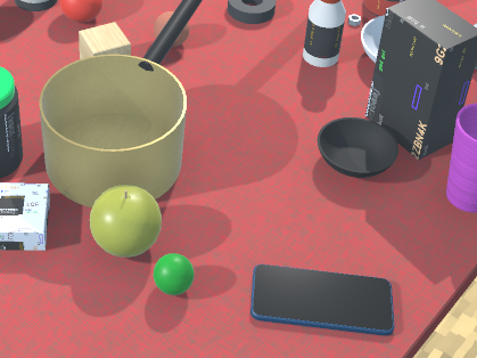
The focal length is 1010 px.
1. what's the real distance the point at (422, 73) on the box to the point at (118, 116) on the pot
0.375 m
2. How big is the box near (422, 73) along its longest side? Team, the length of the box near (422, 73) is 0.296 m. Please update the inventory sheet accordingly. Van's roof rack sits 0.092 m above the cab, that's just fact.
0.296 m
